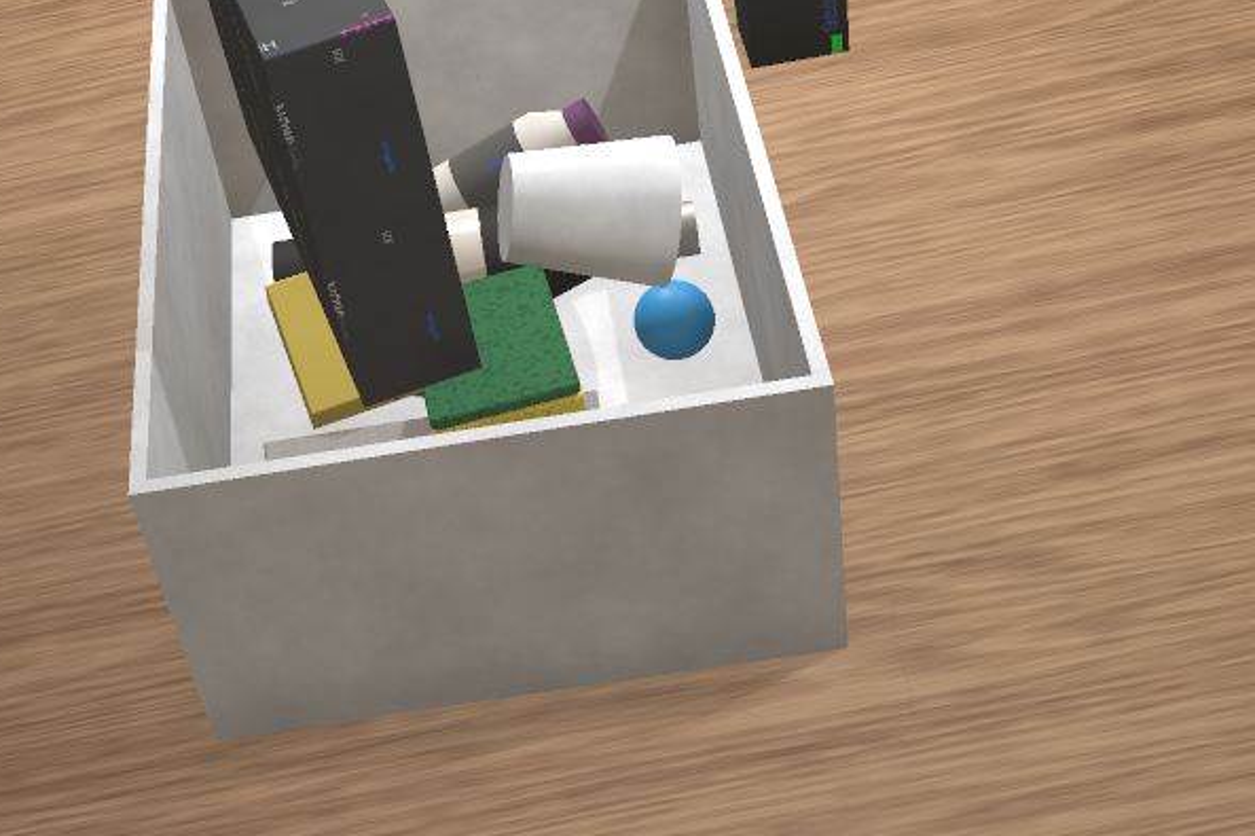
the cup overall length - 8.8 centimeters
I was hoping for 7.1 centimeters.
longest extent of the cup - 8.8 centimeters
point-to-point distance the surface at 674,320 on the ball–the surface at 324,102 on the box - 30.6 centimeters
